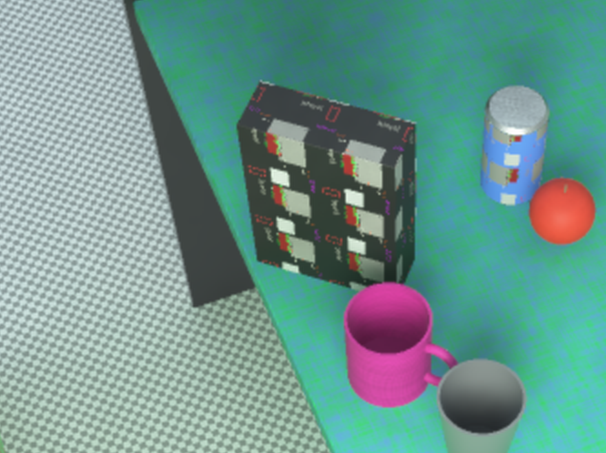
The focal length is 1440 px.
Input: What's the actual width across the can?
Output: 0.06 meters
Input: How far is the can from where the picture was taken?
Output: 1.47 meters
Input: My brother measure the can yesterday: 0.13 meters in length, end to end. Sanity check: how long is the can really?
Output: 0.13 meters
